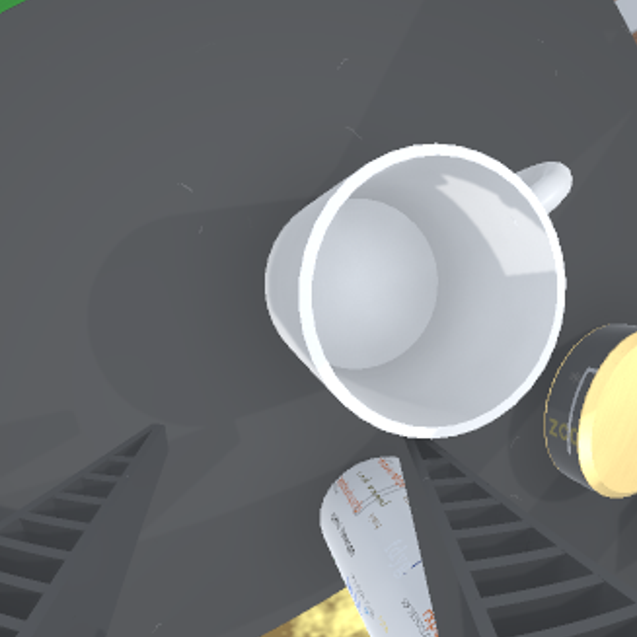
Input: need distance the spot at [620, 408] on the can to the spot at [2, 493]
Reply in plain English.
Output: ~27.3 centimeters
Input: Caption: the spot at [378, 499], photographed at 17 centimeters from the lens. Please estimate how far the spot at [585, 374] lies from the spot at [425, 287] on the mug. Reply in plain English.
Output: It comes to 8.3 centimeters.
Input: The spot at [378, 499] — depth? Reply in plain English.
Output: That's 17 centimeters.
